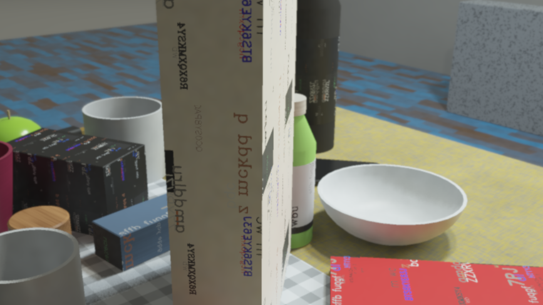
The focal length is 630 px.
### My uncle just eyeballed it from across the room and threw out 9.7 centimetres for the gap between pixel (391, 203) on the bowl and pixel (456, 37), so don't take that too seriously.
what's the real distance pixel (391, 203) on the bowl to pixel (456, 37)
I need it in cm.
257.6 centimetres

